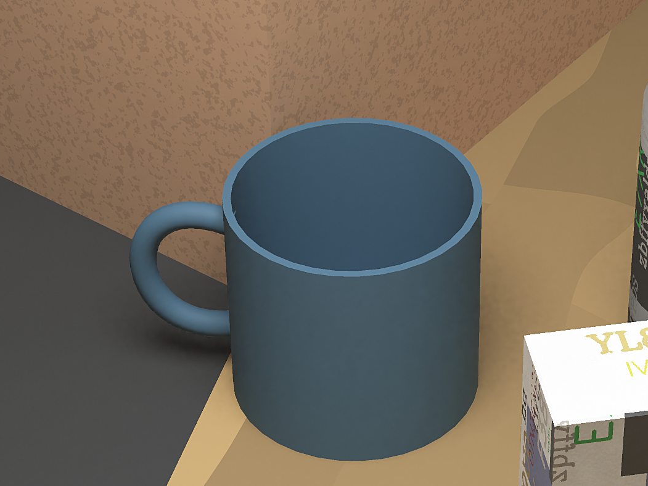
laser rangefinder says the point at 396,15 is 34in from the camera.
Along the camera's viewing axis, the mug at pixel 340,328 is 31in out.
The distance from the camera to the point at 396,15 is 34in.
